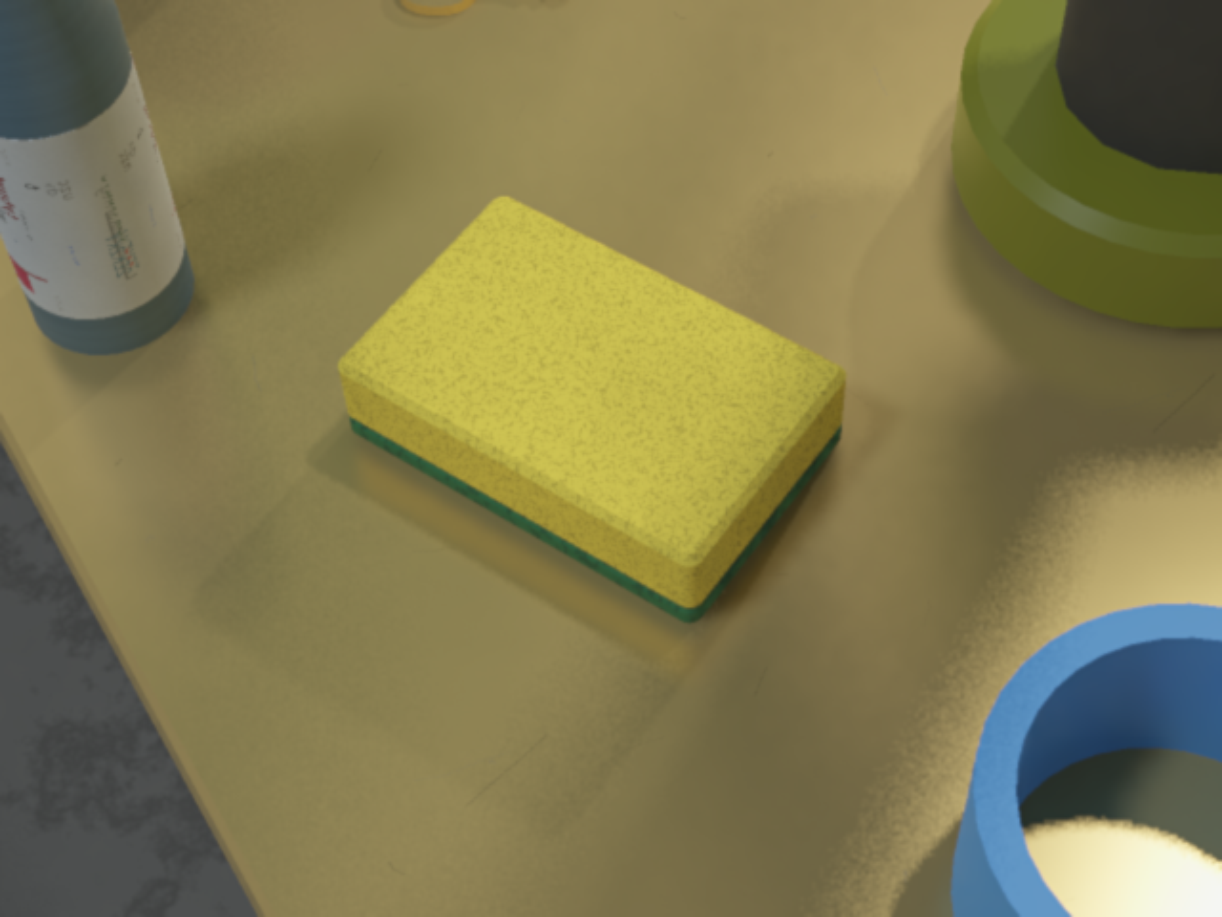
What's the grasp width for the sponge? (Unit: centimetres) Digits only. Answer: 7.2
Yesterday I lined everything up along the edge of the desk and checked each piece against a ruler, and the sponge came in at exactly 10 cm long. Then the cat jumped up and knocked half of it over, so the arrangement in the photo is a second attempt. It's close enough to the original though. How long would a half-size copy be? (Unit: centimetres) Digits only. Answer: 5
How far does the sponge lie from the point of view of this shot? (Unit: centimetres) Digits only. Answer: 48.6
